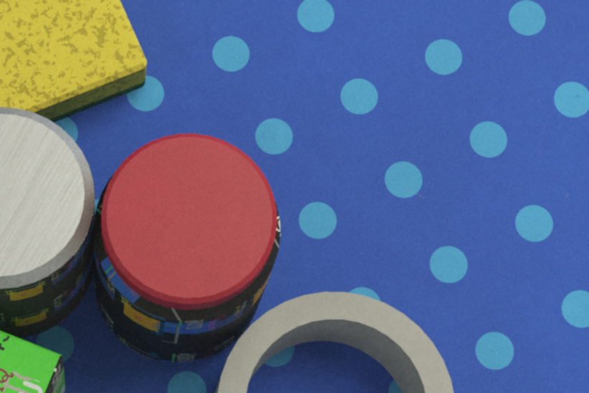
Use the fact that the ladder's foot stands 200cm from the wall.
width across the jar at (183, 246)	7.3cm
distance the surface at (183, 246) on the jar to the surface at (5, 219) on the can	7.1cm
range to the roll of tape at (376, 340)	85.2cm
